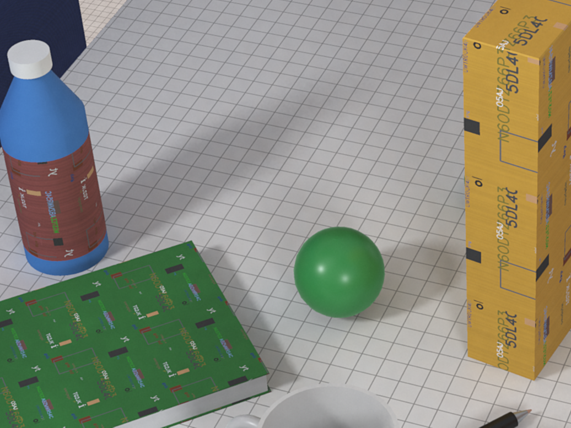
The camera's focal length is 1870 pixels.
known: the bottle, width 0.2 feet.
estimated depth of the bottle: 4.3 feet
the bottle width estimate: 0.2 feet
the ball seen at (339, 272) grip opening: 0.2 feet
